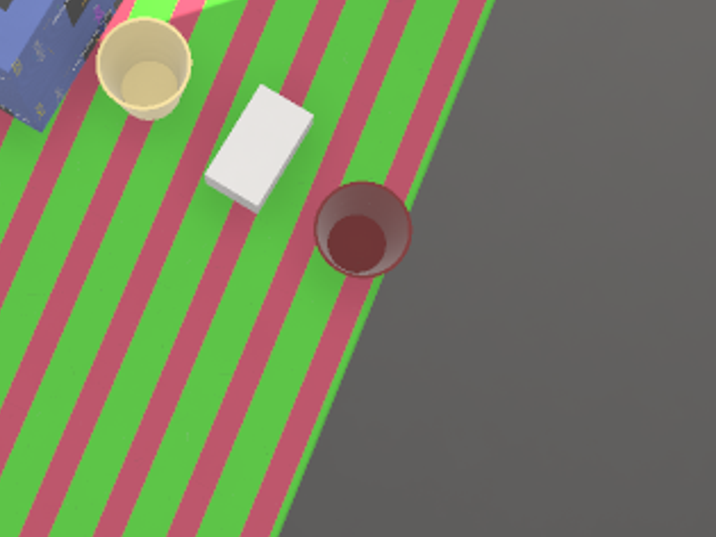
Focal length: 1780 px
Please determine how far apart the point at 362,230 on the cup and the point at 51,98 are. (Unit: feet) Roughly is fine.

1

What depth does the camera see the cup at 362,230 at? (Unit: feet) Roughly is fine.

5

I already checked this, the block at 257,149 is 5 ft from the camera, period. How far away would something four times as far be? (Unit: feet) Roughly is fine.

20

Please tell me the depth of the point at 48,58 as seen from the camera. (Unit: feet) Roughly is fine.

5

